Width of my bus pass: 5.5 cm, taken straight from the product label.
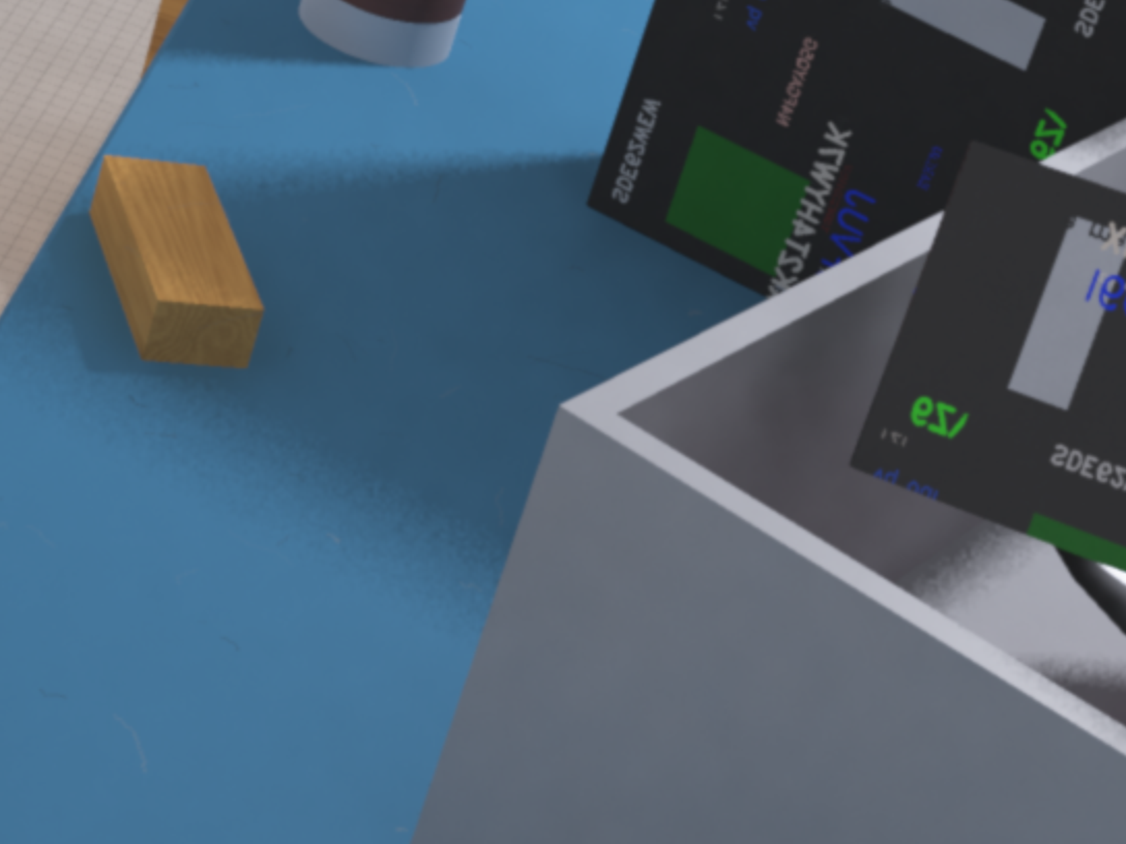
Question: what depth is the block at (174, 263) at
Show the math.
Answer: True size ≈ 3.1 cm
Edges: (114, 283), (235, 240)
Size in pixels = √((235 − 114)² + (283 − 240)²) = 128 px
Focal length ≈ 3420 px
Depth = focal length × true size / size in pixels = 3420 × 3.1 / 128 = 82.8 cm
